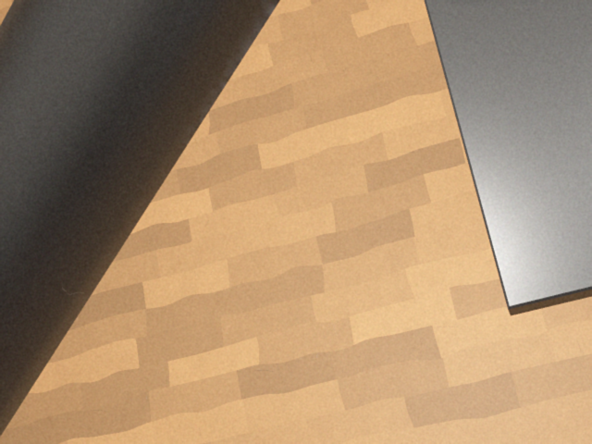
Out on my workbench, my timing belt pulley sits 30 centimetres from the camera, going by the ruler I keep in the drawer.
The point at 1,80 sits 16.4 centimetres from the camera.
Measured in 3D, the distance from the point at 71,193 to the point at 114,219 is 1.2 centimetres.
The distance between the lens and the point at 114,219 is 17.6 centimetres.
